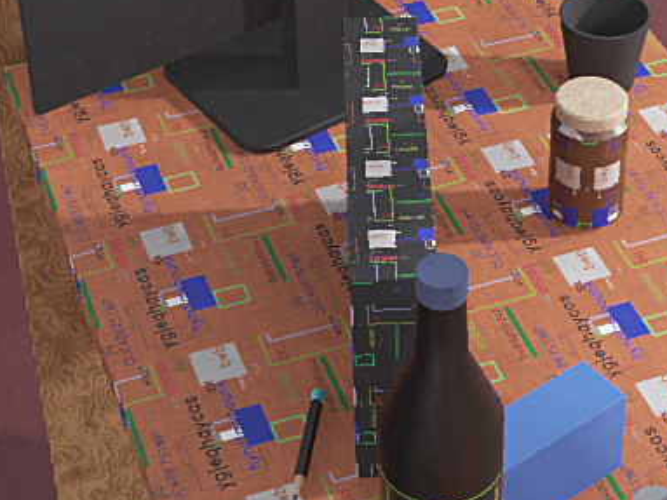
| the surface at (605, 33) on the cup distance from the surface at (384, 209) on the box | 496 mm |
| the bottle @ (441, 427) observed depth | 1133 mm |
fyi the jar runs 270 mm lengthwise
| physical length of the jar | 270 mm |
